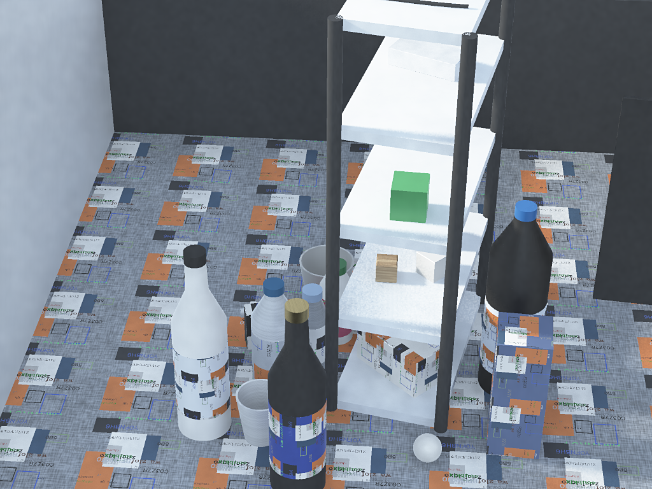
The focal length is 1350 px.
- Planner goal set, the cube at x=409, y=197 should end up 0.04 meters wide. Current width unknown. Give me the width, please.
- 0.05 meters
